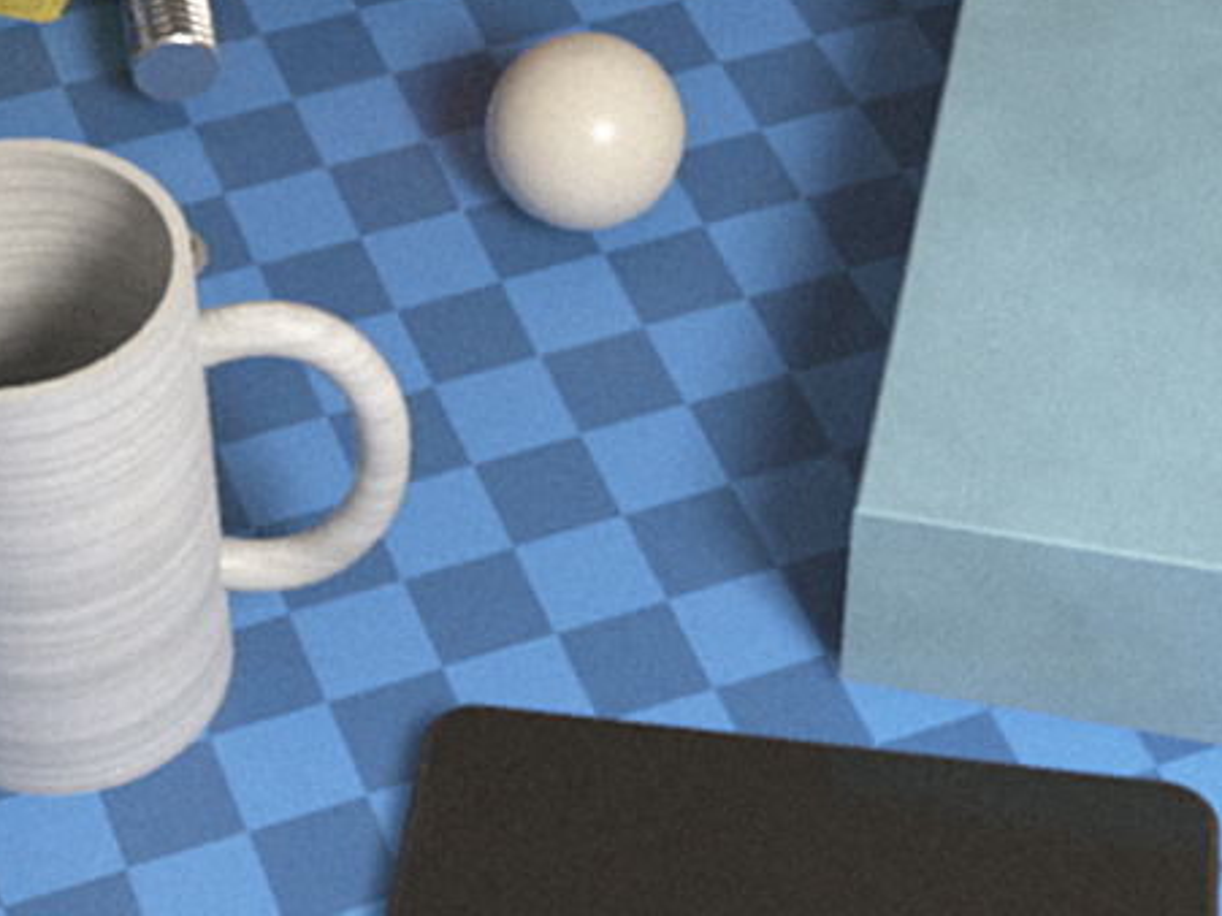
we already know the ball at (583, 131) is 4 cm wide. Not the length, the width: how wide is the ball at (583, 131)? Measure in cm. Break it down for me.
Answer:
Real span ~ 4.0 cm (given)
There's nothing to calculate: the width is 4.0 cm.
